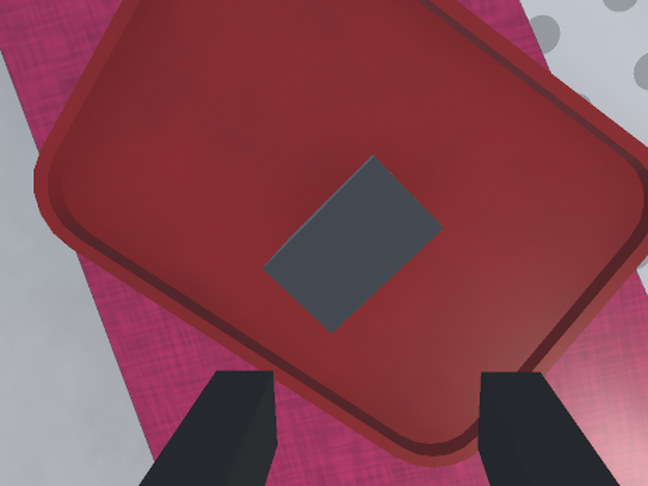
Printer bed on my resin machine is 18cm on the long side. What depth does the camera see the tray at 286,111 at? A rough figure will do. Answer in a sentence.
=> The tray at 286,111 has a depth from the camera of 21cm.
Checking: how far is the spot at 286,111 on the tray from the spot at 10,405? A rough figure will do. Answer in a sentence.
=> In the real scene, the spot at 286,111 on the tray and the spot at 10,405 are separated by 32cm, point to point.
